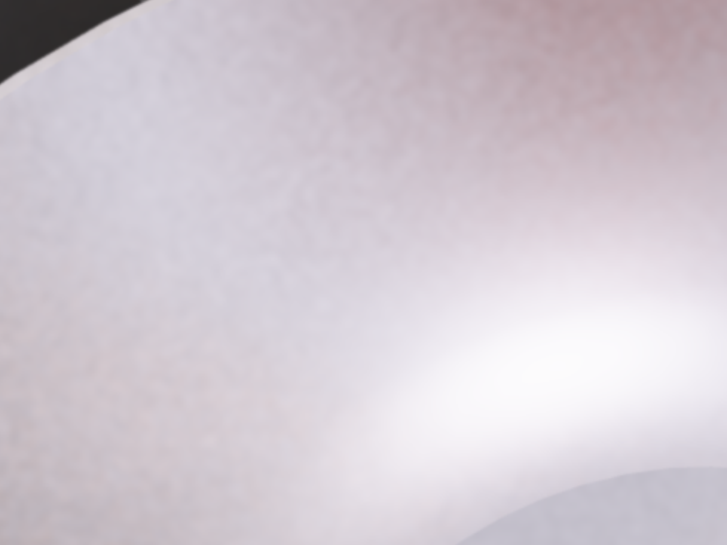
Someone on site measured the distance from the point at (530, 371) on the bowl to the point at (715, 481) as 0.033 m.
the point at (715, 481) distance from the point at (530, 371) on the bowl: 0.033 m
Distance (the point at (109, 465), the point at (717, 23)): 0.095 m
